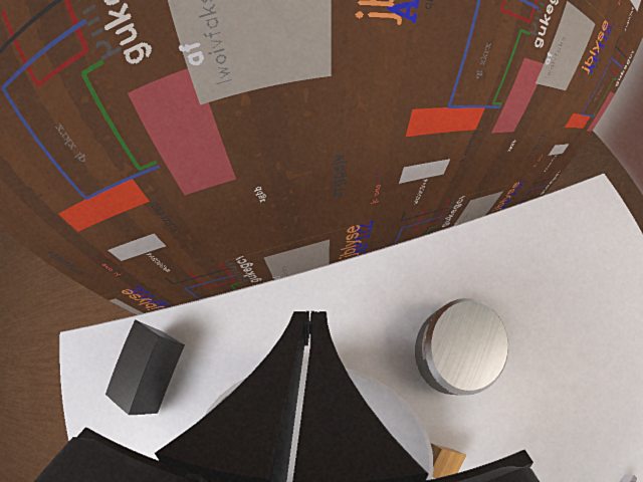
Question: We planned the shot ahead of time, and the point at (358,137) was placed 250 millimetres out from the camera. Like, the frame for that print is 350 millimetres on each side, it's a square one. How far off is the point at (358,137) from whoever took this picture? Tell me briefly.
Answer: The depth of the point at (358,137) is 250 millimetres.

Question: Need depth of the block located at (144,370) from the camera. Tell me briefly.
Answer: The depth of the block located at (144,370) is 161 millimetres.

